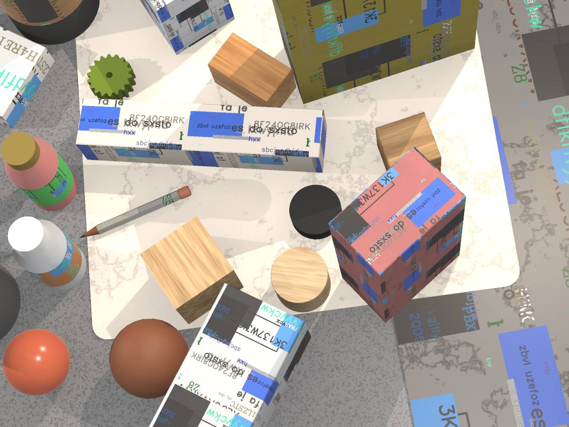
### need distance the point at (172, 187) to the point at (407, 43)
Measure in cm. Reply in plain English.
Approximately 24.7 cm.

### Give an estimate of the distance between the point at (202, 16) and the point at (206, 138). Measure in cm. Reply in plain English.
12.1 cm or so.

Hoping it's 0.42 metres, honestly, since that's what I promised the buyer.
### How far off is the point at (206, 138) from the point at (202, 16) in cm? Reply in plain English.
Looks like 12.1 cm.

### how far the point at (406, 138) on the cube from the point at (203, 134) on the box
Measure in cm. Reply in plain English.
About 17.8 cm apart.

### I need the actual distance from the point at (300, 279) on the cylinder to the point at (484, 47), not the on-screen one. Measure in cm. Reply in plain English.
96.4 cm

